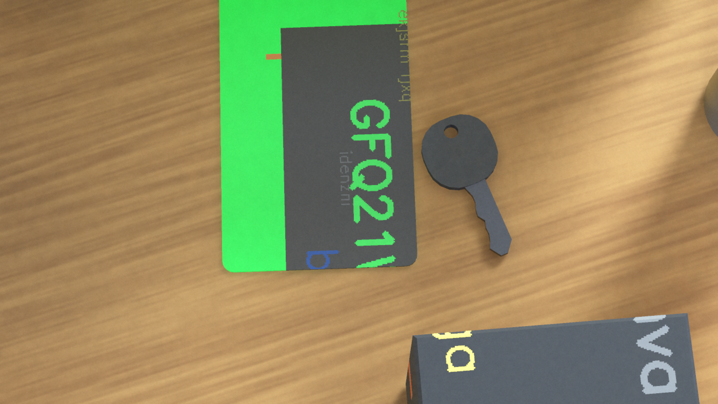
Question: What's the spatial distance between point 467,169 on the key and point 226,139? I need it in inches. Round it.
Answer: 3 inches

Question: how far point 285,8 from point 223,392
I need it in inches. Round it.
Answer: 4 inches

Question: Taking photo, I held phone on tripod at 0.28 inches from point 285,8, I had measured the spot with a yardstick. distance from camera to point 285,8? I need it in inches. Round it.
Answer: I think there's been a mix-up: it looks like 17 inches, not 0.28 inches.

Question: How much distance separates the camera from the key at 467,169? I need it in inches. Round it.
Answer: 16 inches

